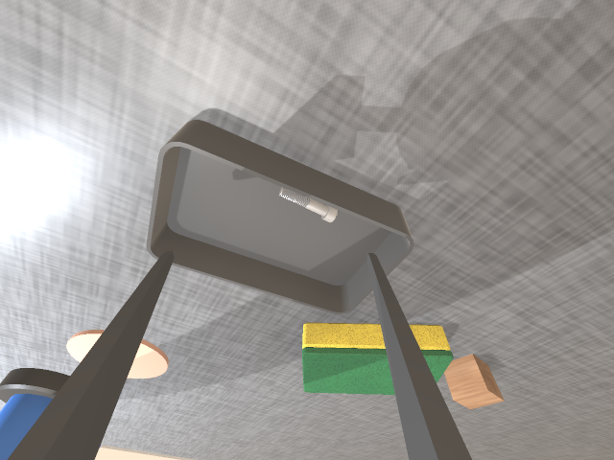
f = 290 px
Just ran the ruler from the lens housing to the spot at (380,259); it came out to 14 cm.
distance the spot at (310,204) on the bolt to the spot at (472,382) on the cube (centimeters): 19
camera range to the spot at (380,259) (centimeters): 14
